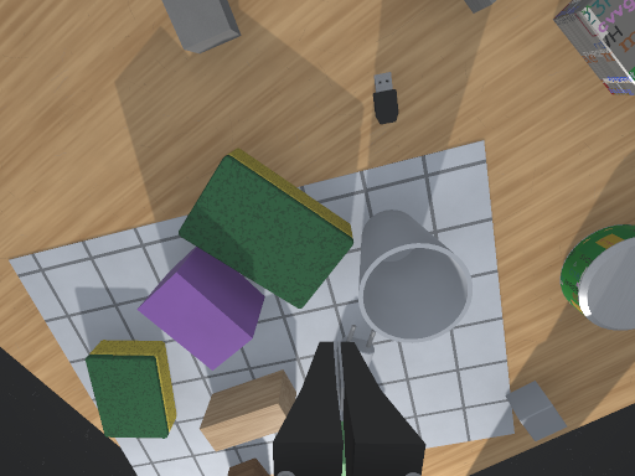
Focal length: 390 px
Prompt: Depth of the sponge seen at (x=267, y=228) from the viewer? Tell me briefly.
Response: The sponge seen at (x=267, y=228) sits about 28.7 cm away.

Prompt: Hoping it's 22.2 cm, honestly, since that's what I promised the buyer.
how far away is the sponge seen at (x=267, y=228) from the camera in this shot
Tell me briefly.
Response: I'd estimate 28.7 cm.

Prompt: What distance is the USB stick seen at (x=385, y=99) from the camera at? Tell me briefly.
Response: The camera is 28.2 cm from the USB stick seen at (x=385, y=99).

